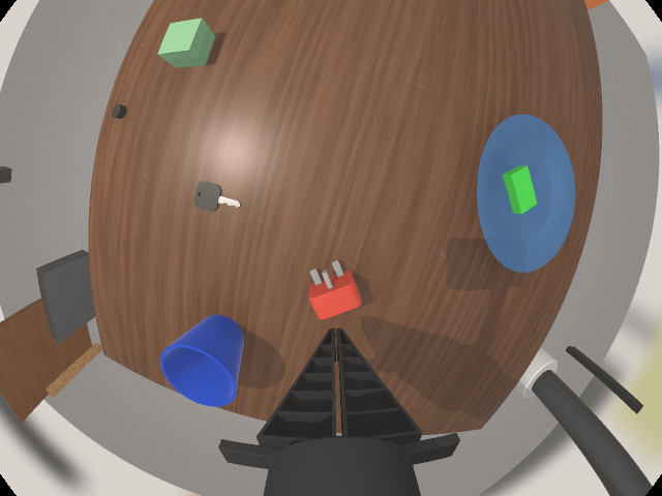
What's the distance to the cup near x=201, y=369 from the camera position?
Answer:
Close to 224 millimeters.
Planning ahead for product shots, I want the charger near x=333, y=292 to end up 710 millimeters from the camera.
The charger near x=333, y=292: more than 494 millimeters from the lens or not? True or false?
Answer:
false
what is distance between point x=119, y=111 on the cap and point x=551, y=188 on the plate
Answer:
approx 525 millimeters
